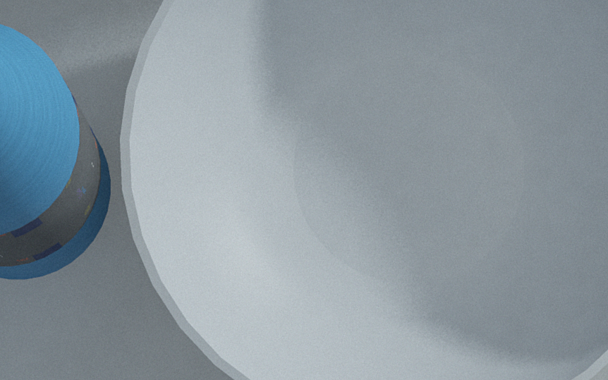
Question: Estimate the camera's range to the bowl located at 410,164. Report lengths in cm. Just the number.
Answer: 105

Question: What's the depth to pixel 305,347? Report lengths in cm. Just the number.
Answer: 102.8

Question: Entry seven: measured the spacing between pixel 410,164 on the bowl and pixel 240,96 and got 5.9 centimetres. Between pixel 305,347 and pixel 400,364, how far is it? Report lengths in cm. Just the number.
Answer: 3

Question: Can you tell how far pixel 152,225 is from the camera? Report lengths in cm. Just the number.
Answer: 101

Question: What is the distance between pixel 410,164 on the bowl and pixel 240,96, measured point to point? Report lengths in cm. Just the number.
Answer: 5.9

